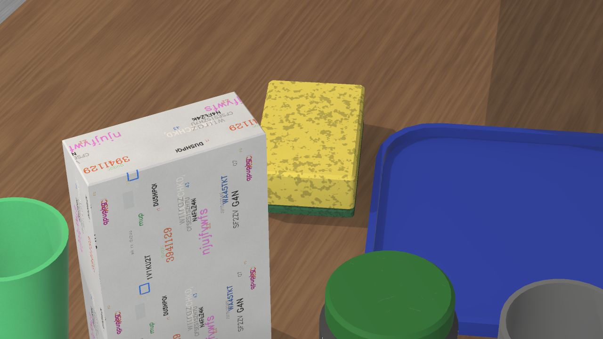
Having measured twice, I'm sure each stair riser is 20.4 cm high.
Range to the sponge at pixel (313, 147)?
90.7 cm
